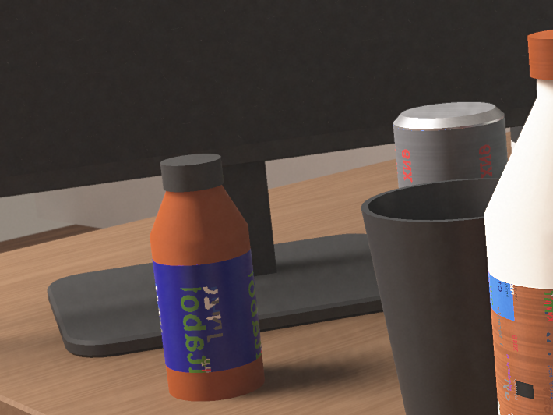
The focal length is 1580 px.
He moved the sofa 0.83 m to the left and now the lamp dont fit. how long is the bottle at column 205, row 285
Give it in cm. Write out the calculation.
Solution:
Distance ≈ 78.3 cm
Edges: (189, 154), (218, 399)
Span in pixels = √((218 - 189)² + (399 - 154)²) = 247 px
Actual span = distance · span in pixels / focal length = 78.3 · 247 / 1580 = 12.2 cm
